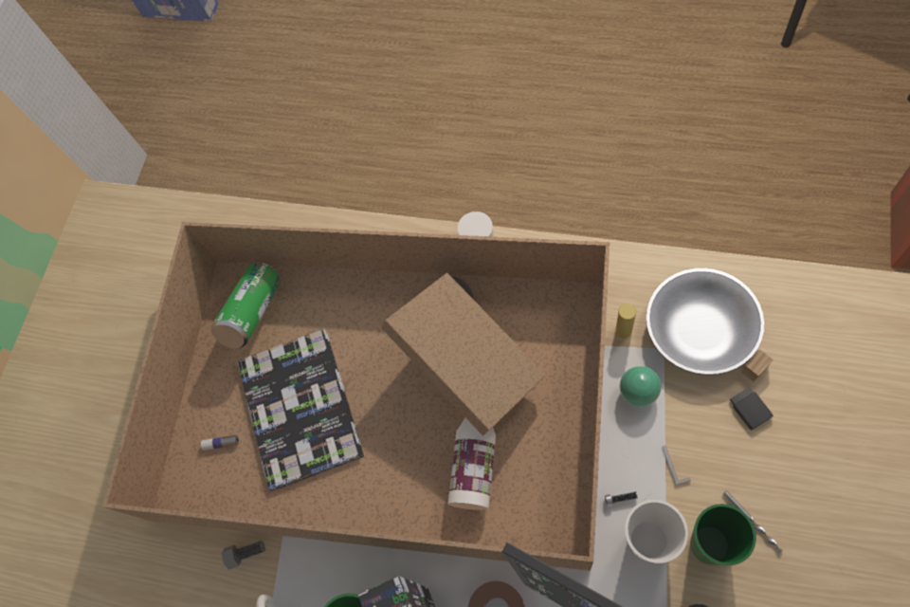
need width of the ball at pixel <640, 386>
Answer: Just about 5.3 cm.
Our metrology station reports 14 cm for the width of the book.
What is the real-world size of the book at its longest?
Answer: 20.4 cm end to end.
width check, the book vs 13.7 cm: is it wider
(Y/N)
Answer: Y
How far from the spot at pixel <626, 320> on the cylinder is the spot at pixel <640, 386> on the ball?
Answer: Straight line: 9.2 cm.
